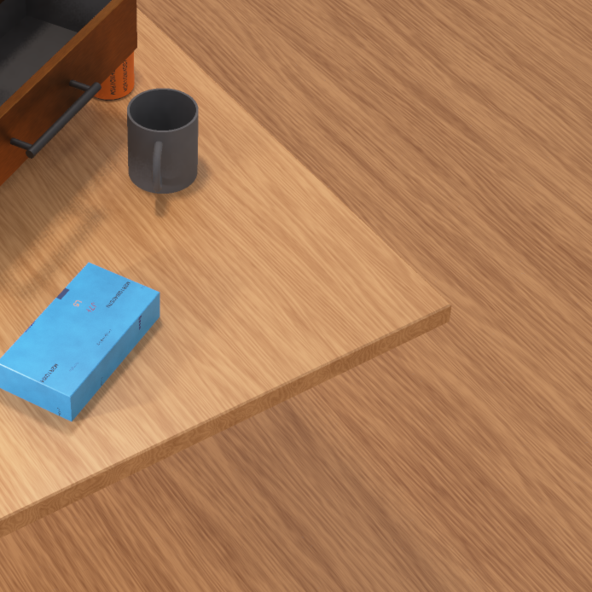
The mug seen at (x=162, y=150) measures 0.08 metres across.
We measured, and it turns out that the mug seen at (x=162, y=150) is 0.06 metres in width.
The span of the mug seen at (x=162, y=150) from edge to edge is 0.06 metres.
